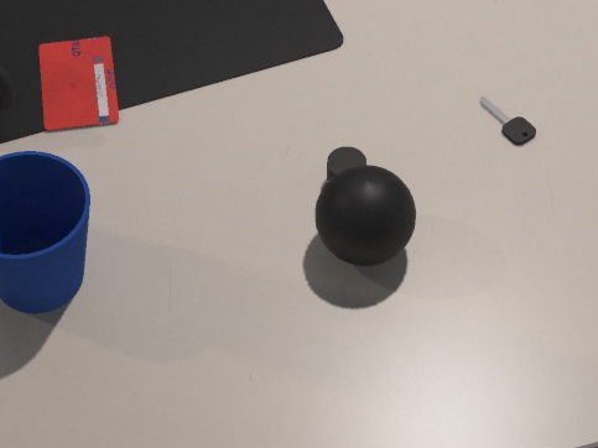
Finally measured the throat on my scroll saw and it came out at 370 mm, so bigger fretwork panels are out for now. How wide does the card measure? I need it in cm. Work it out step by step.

Distance: about 111.2 cm
Edge pixels: (42, 87), (114, 79)
Span in the image = sqrt((114 - 42)^2 + (87 - 79)^2) = 72 px
Focal length: about 1510 px
Actual span = distance * span in the image / focal length = 111.2 * 72 / 1510 = 5.3 cm
